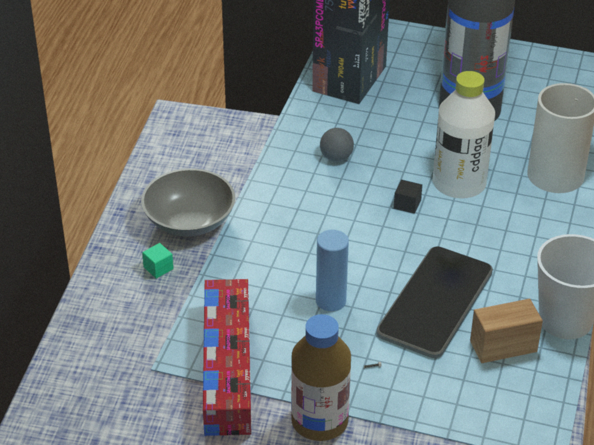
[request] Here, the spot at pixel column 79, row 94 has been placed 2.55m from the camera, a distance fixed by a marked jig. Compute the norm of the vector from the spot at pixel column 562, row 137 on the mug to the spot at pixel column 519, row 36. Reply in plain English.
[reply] I get 0.36m.
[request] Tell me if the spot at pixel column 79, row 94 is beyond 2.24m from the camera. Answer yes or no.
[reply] Yes
